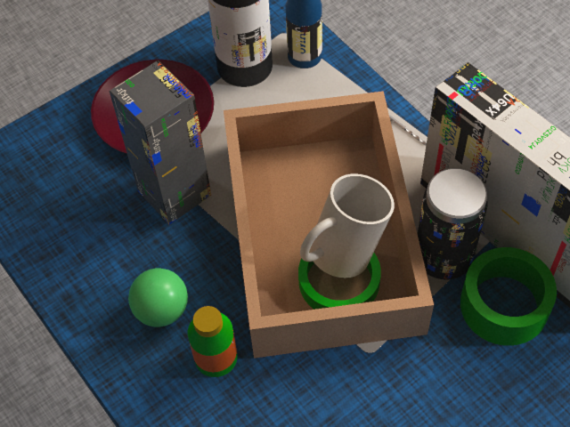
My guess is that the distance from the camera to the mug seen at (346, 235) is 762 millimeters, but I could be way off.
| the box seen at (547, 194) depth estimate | 1023 millimeters |
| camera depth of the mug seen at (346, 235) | 1057 millimeters |
